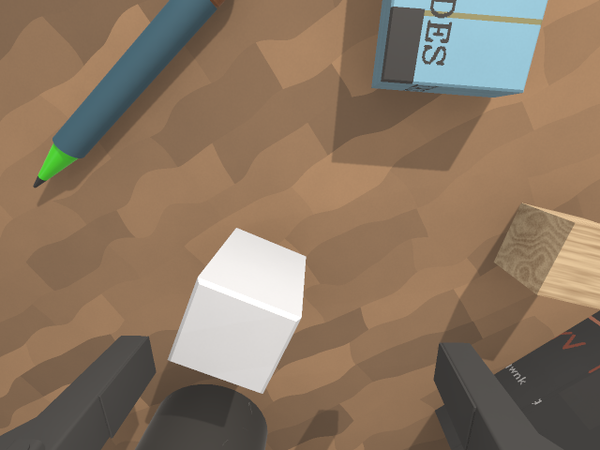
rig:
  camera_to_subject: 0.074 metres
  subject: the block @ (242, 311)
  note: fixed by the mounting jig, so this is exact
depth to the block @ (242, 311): 0.074 metres
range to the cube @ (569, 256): 0.082 metres
